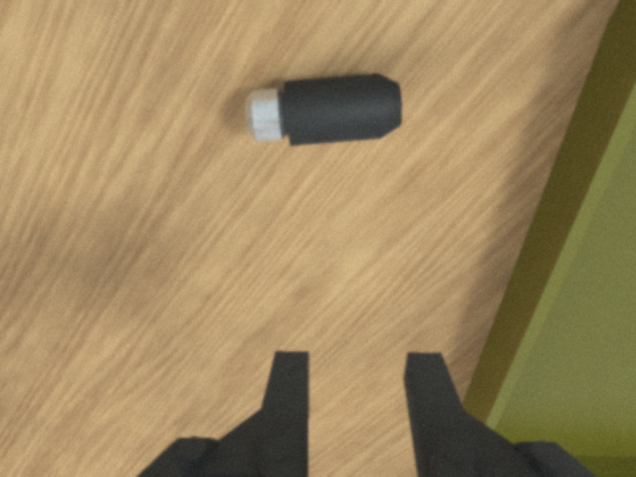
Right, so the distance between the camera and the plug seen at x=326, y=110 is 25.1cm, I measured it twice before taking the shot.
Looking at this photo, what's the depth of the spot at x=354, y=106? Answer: 25.1cm.
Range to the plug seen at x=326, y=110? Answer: 25.1cm.
